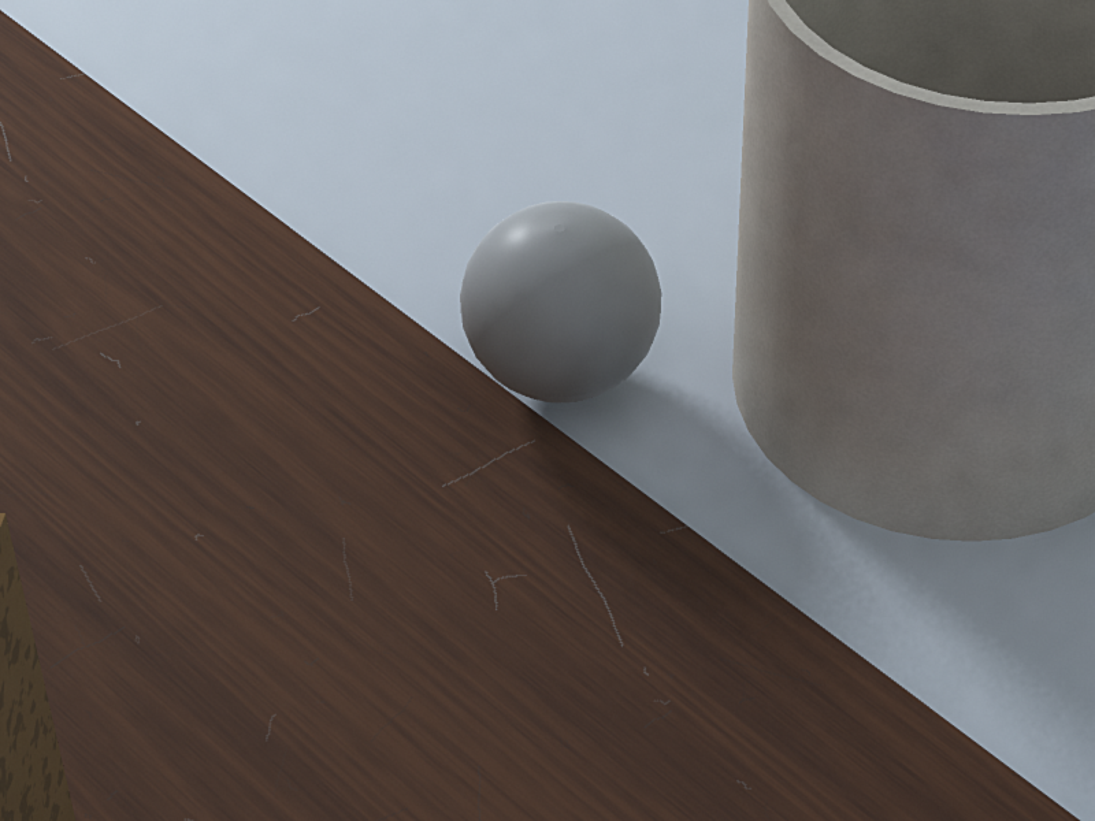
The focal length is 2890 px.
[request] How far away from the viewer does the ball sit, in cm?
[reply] 55.1 cm
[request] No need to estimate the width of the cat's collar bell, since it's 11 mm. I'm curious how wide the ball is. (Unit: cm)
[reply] 3.9 cm
